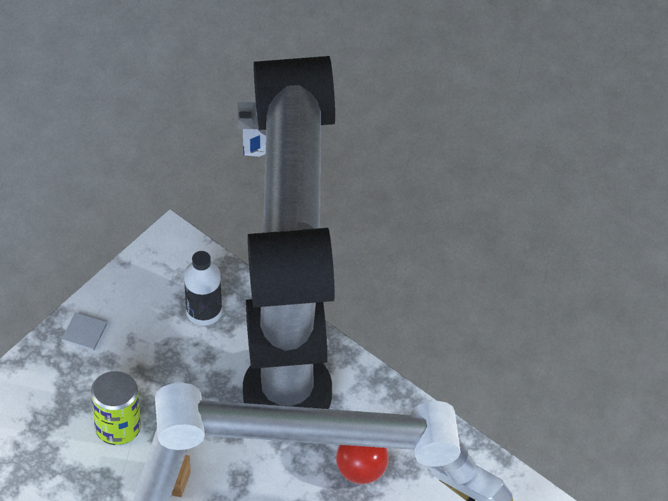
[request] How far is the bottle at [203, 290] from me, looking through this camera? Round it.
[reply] 5.2 meters
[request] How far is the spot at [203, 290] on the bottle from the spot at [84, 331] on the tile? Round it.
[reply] 0.2 meters
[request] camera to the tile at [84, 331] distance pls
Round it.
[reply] 5.3 meters
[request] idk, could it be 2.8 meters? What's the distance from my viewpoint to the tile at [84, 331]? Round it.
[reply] 5.3 meters
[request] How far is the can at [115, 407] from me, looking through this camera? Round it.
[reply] 5.1 meters
